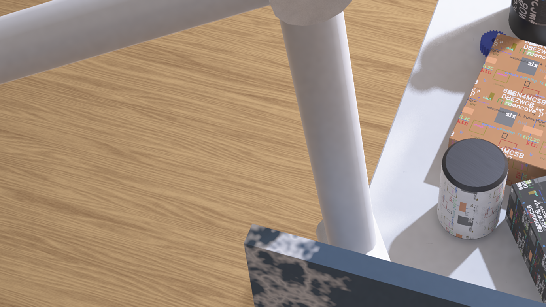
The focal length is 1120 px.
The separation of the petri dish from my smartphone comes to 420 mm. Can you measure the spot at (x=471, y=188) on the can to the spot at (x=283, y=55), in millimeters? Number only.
1172

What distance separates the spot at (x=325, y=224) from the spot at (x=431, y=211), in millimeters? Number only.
346

